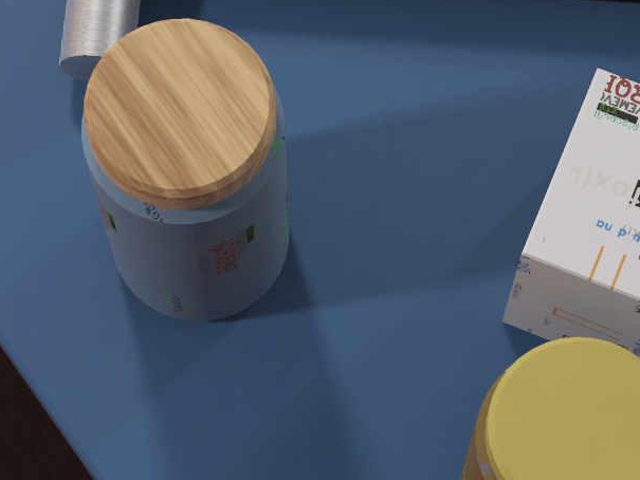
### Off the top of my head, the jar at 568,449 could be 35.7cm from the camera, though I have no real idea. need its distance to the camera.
Roughly 67.8cm.

